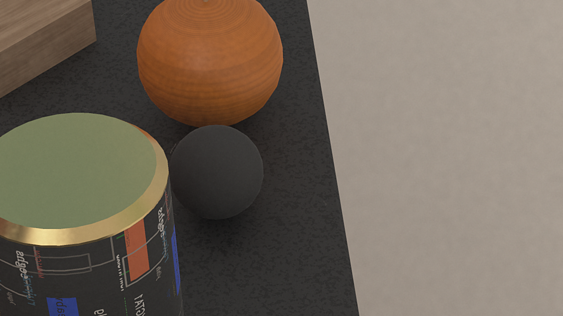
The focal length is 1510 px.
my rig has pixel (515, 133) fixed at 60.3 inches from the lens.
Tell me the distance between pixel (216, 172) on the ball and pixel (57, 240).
4.9 inches

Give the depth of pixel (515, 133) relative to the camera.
60.3 inches

